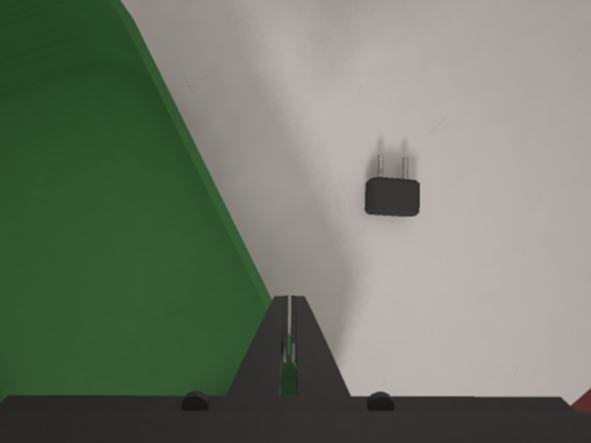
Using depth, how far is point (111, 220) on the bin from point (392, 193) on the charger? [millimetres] 181
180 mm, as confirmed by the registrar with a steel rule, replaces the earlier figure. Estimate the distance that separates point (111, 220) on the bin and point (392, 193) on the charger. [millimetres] 180
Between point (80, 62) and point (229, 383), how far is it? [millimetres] 218
